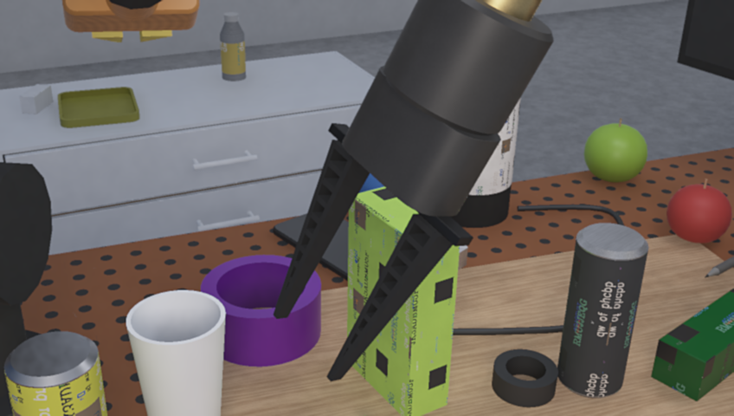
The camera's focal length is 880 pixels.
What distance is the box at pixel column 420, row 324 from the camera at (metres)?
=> It's about 0.638 metres away.
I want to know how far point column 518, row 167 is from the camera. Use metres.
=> I'd say 3.075 metres.
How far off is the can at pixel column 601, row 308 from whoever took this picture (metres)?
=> About 0.662 metres.
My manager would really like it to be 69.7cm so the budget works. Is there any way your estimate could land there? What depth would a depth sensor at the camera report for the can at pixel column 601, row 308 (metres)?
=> 0.662 metres.
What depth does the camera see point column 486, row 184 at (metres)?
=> 0.938 metres from the camera.
